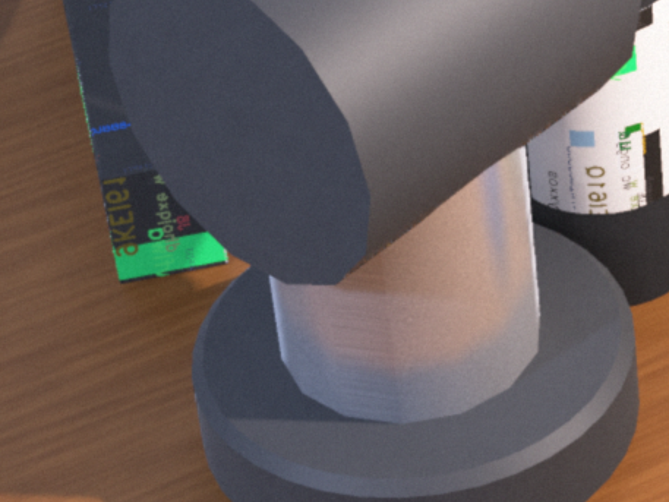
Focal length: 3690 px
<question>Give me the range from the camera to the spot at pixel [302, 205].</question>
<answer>1.04 m</answer>
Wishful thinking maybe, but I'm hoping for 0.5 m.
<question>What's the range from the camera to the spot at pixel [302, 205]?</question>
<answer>1.04 m</answer>
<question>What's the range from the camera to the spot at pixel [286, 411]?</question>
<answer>1.13 m</answer>
